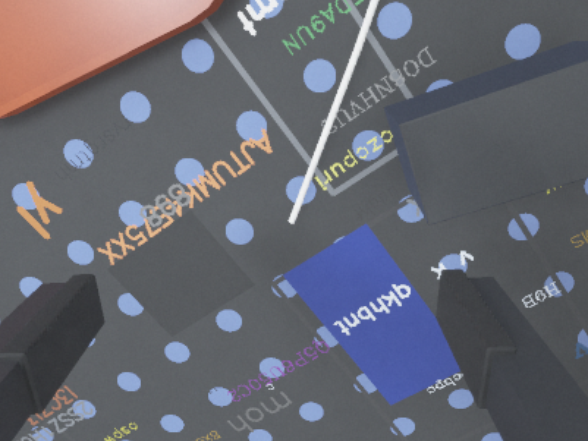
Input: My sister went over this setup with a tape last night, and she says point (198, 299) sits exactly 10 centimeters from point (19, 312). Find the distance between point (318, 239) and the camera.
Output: 16.2 centimeters
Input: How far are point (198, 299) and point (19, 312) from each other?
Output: 10 centimeters
